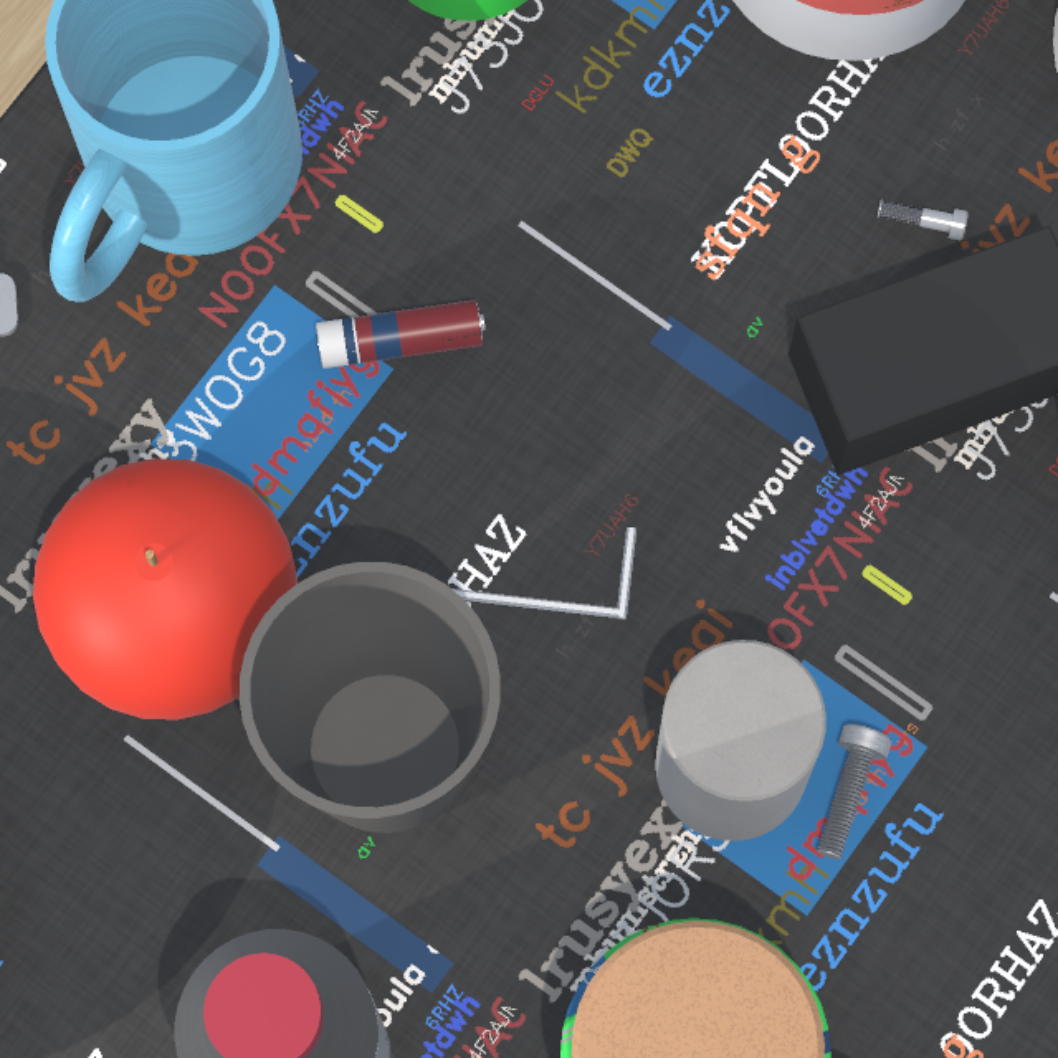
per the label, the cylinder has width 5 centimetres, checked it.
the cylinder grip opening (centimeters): 5
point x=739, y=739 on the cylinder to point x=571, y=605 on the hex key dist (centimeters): 12
